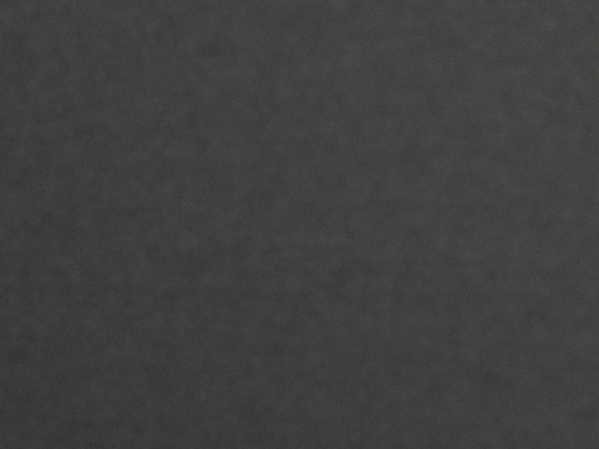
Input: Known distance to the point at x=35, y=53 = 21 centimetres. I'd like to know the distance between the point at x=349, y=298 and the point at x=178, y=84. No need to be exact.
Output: 4 centimetres
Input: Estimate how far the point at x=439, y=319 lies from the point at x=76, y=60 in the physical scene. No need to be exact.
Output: 7 centimetres
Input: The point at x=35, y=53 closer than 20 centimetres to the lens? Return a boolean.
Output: False
